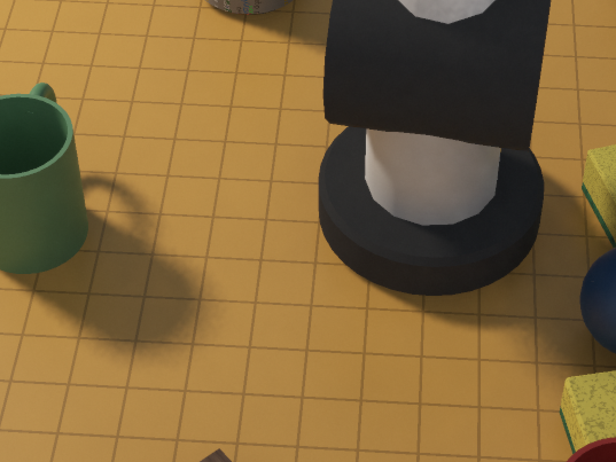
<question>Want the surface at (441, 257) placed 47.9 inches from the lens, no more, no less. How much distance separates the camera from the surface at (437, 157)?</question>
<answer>35.6 inches.</answer>
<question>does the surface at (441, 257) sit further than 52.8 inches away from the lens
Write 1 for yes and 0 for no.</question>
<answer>0</answer>
